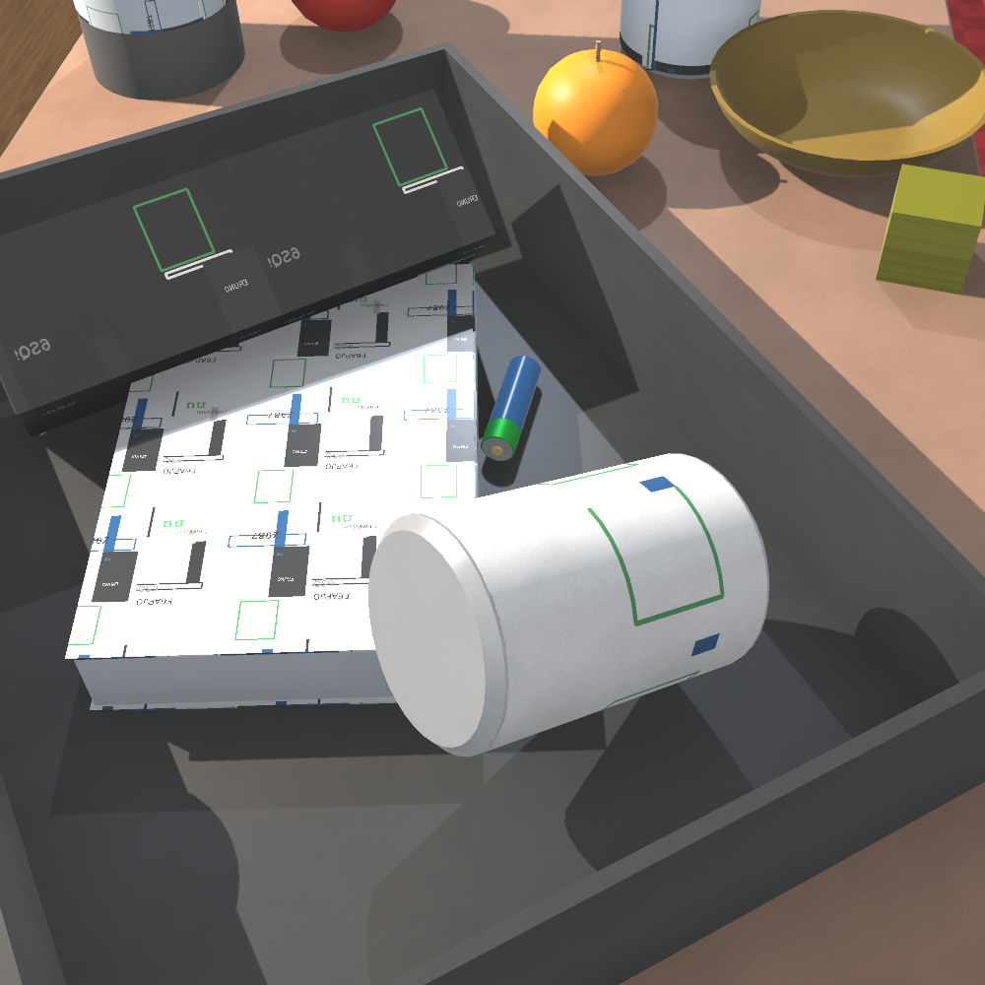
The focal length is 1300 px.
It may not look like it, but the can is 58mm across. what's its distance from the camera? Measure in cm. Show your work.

Physical size = 5.8 cm (as stated)
Endpoints: (541, 484), (598, 710)
Size in the image = sqrt((598 - 541)**2 + (710 - 484)**2) = 233 px
Distance from the camera = focal length * physical size / size in the image = 1300 * 5.8 / 233 = 32.4 cm
